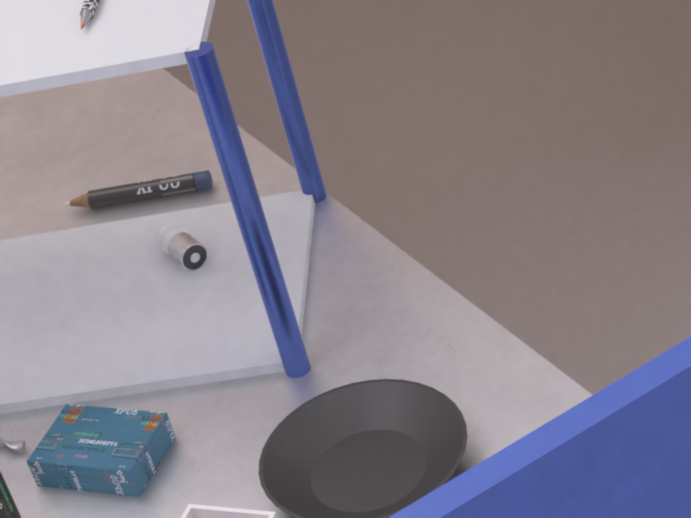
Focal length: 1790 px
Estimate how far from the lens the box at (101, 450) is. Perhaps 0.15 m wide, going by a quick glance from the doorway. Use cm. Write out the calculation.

Actual size ≈ 9.8 cm
Edge pixels: (39, 442), (164, 456)
Apparent size = √((164 - 39)² + (456 - 442)²) = 126 px
Distance from the camera = focal length × actual size / apparent size = 1790 × 9.8 / 126 = 139.2 cm
